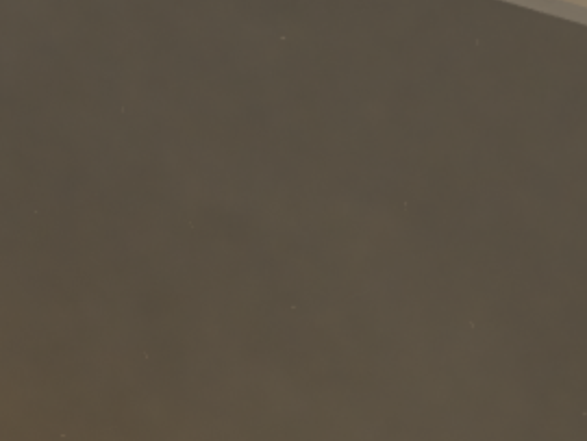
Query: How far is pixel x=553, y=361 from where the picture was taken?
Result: 55.2 cm
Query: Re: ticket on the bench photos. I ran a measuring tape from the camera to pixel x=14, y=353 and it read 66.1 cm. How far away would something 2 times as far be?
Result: 132.2 cm
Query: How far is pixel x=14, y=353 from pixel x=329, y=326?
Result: 11.3 cm
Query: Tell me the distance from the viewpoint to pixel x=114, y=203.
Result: 60.4 cm
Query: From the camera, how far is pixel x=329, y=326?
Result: 58.6 cm
